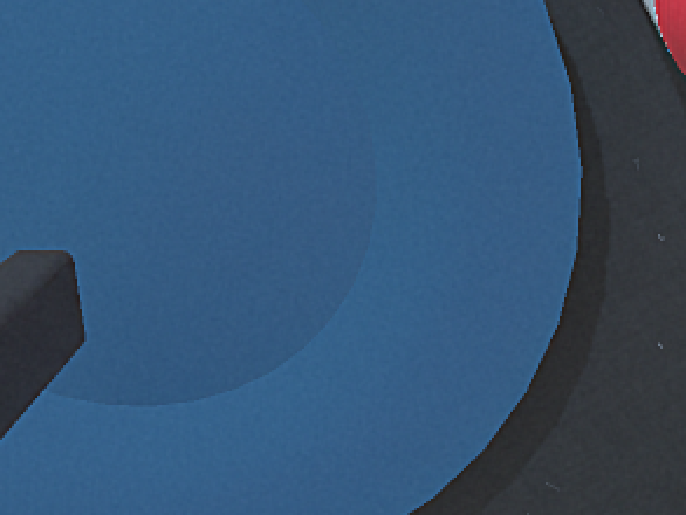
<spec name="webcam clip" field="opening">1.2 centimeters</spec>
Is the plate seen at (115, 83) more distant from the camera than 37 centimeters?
No.

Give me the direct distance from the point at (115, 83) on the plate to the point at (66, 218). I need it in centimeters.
4.3

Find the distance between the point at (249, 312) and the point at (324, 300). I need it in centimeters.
2.2

